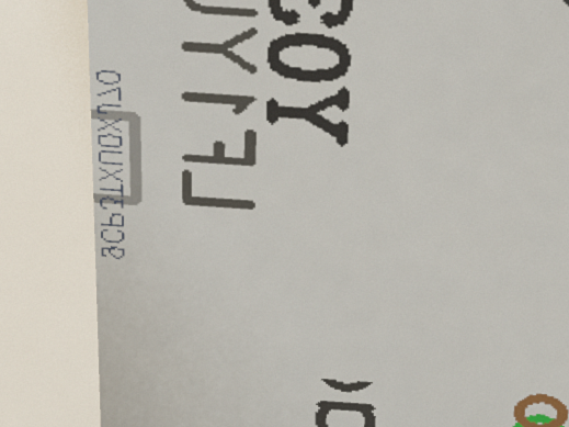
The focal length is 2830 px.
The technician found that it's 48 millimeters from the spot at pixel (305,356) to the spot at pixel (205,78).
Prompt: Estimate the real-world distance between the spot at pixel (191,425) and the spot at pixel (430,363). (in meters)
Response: 0.036 metres

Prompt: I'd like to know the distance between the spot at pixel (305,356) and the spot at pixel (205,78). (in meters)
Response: 0.048 metres

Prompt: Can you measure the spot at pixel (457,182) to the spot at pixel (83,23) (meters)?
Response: 0.181 metres

